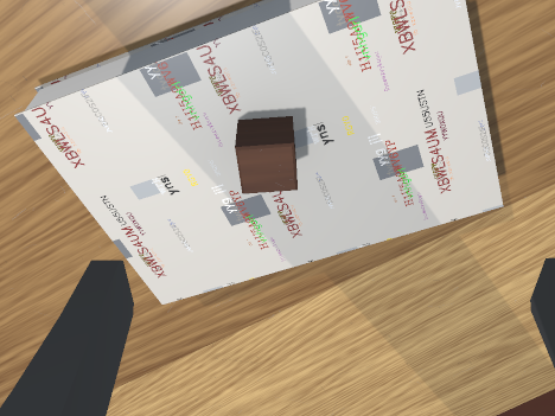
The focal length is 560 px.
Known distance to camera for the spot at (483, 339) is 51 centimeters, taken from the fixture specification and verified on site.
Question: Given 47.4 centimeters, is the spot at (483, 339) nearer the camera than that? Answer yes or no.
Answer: No

